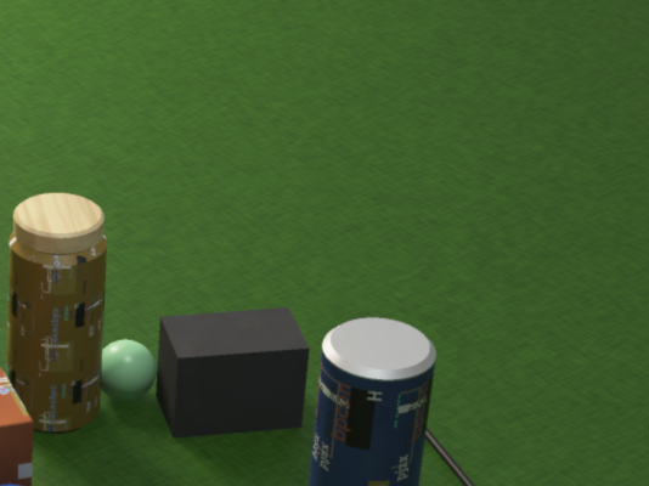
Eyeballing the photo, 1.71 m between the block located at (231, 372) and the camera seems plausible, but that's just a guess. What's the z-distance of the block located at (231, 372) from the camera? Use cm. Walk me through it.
Physical span ≈ 9.6 cm
Edge pixels: (157, 378), (306, 367)
Apparent span = √((306 − 157)² + (378 − 367)²) = 149 px
Focal length ≈ 2410 px
Distance = focal length × physical span ÷ apparent span = 2410 × 9.6 ÷ 149 = 155.3 cm
